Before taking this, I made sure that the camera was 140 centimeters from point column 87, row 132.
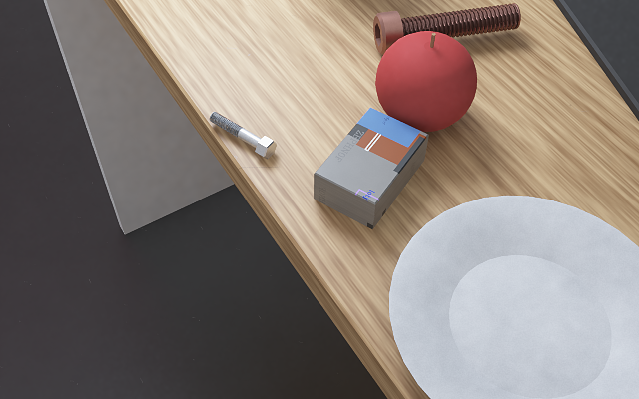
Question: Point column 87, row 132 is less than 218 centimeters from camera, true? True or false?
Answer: true

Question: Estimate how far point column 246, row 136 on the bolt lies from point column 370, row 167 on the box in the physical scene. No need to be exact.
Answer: around 9 centimeters

